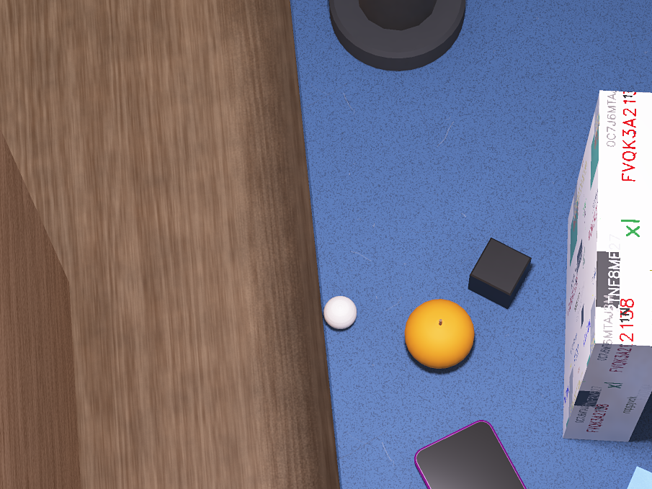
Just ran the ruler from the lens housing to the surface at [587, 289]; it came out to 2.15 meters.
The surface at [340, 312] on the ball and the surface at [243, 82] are 1.51 meters apart.
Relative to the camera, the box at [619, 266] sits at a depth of 2.05 meters.
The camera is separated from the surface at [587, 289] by 2.15 meters.
